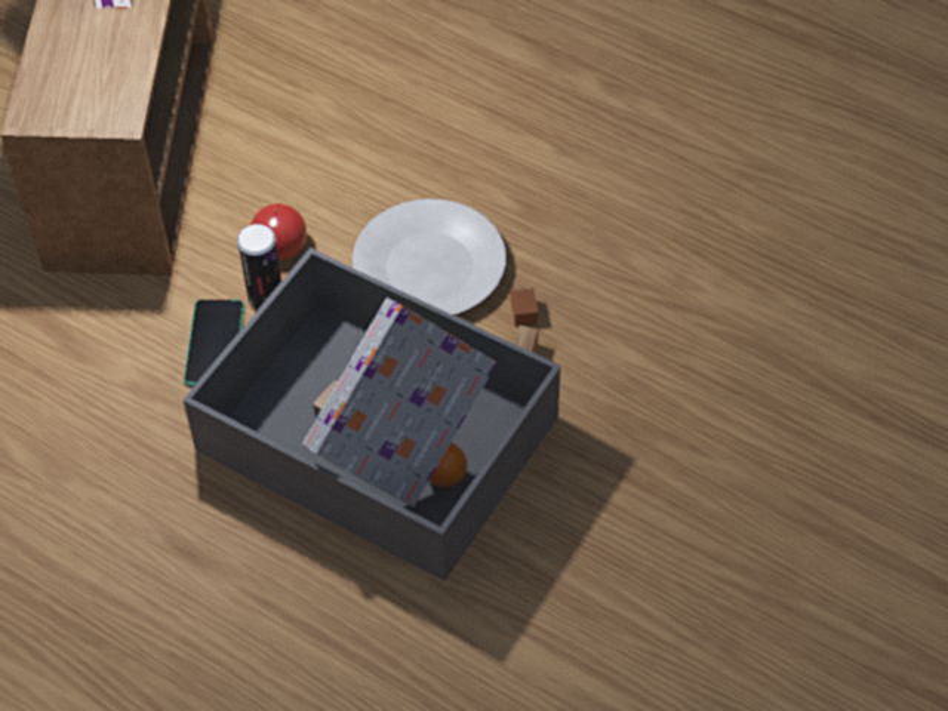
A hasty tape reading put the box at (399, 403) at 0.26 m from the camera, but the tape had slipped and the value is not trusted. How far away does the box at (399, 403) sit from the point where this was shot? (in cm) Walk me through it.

True size ≈ 16.5 cm
Endpoints: (345, 372), (454, 435)
Apparent size = √((454 − 345)² + (435 − 372)²) = 126 px
Focal length ≈ 1840 px
Depth = focal length × true size ÷ apparent size = 1840 × 16.5 ÷ 126 = 241.0 cm
